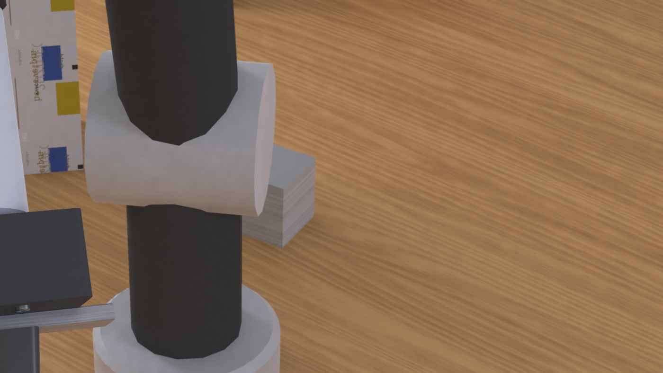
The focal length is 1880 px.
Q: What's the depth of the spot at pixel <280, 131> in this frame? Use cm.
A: Approximately 119.6 cm.
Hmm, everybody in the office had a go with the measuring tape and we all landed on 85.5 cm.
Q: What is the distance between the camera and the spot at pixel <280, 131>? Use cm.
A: 85.5 cm.
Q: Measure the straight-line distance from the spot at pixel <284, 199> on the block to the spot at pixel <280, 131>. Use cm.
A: Approximately 9.2 cm.
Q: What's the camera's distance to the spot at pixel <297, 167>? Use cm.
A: Approximately 77.8 cm.
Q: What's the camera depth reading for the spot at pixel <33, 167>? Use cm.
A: Approximately 81.8 cm.
